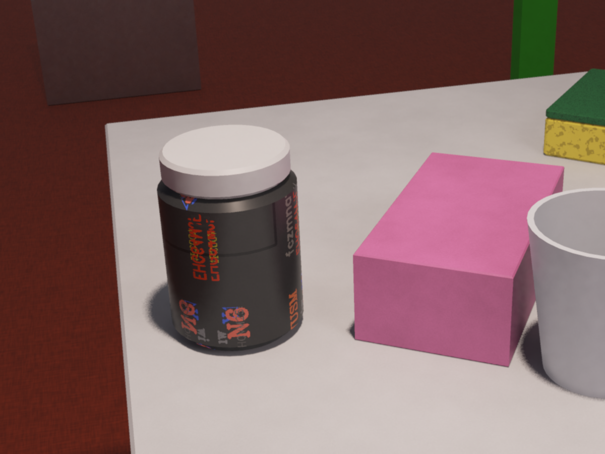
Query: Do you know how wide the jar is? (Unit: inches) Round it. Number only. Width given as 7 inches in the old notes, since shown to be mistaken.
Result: 3
